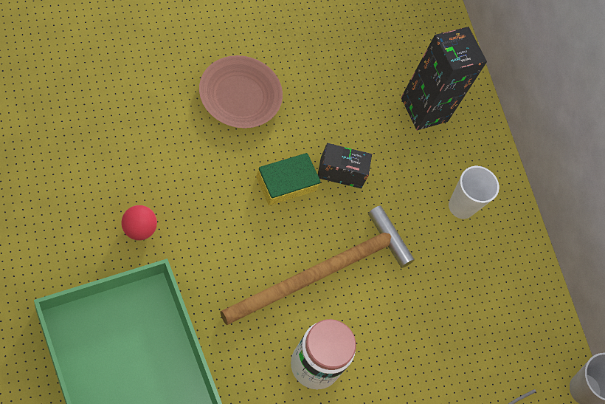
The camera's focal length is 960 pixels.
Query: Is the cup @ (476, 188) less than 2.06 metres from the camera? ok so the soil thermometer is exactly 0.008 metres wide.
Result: Yep
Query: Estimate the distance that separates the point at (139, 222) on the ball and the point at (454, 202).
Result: The segment joining the point at (139, 222) on the ball and the point at (454, 202) has a length of 0.54 metres.
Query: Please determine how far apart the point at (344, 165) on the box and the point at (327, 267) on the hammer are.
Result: Straight-line distance, the point at (344, 165) on the box to the point at (327, 267) on the hammer: 0.18 metres.
